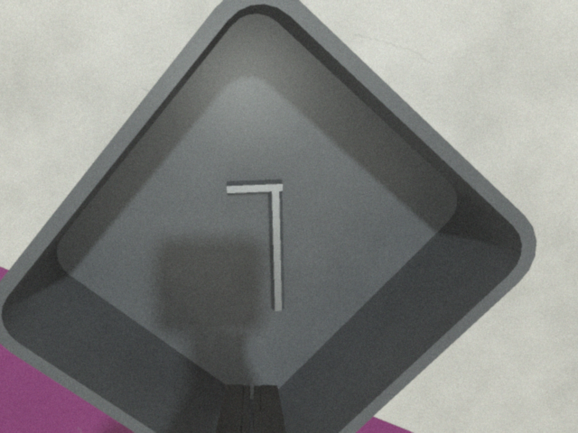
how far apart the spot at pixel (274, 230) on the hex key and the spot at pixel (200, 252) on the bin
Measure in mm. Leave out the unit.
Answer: 37
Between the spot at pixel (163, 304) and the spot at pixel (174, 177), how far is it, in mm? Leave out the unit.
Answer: 64
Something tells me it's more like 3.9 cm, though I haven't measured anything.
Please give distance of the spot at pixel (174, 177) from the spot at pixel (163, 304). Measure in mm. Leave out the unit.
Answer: 64
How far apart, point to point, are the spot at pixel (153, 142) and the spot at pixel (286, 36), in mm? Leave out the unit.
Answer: 73
